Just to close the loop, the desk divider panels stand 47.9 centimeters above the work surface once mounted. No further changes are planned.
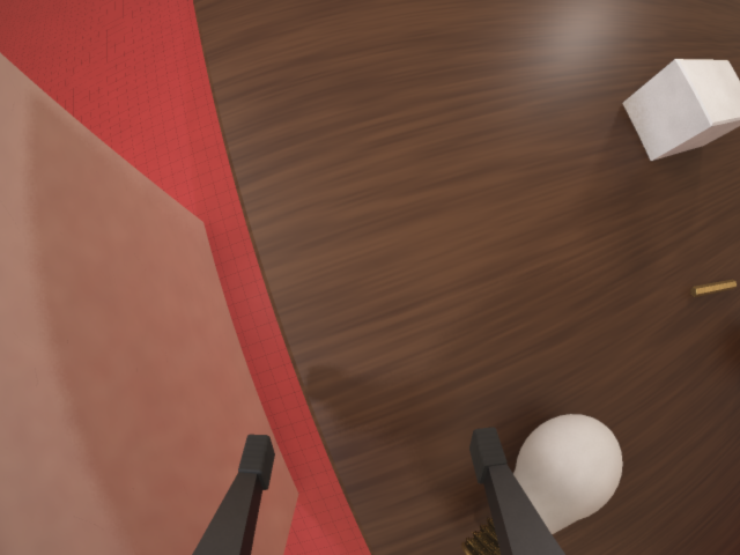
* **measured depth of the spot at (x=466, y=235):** 17.3 centimeters
